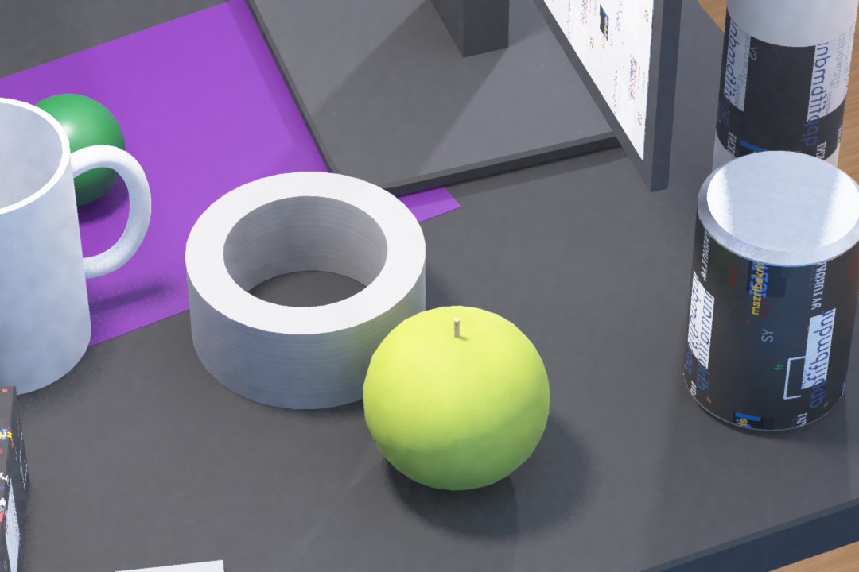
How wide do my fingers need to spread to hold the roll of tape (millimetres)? approx. 108 mm
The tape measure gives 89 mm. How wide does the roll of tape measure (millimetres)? 89 mm
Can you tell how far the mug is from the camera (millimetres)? approx. 1005 mm
